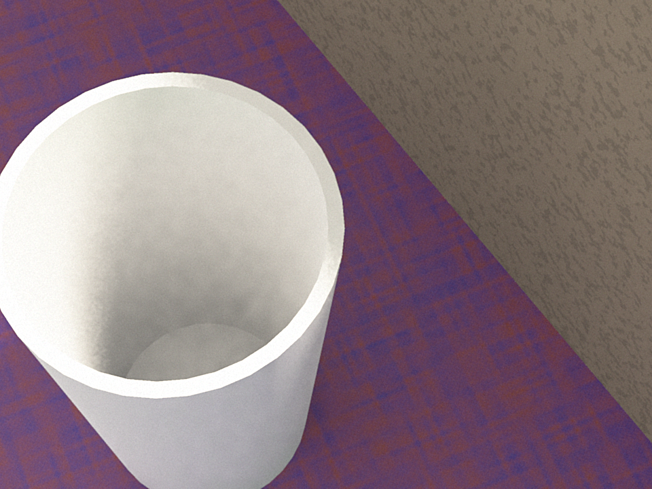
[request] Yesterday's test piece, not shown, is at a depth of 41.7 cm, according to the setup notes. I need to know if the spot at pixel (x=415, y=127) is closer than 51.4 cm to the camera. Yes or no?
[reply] yes
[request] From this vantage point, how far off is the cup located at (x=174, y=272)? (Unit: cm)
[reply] 40.4
